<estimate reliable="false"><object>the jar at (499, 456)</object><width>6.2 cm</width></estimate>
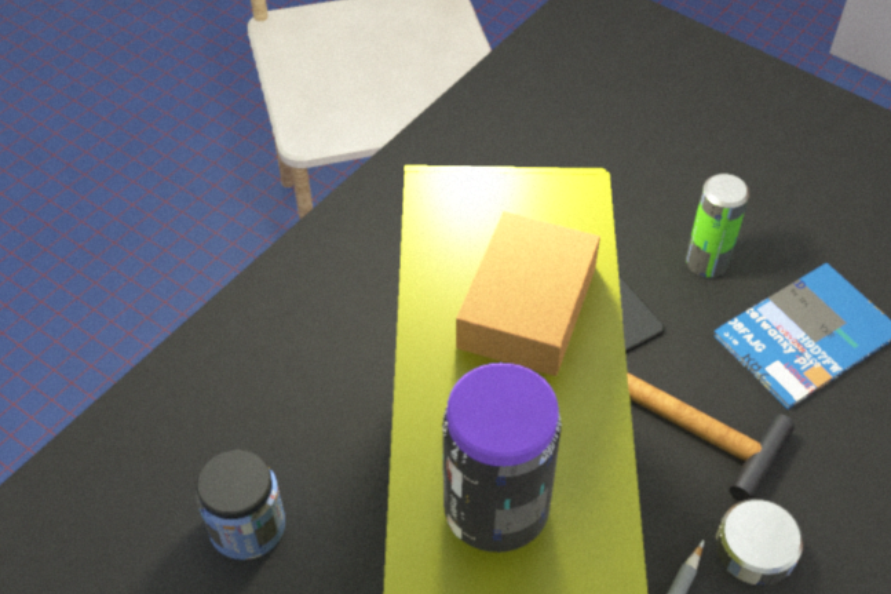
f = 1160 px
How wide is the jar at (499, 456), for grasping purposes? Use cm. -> 7.3 cm
